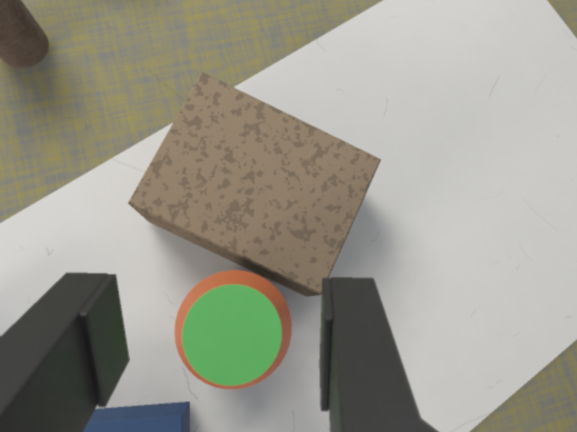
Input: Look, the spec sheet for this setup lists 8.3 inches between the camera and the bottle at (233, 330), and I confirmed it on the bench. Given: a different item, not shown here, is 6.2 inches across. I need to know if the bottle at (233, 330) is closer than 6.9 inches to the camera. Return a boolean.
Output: False
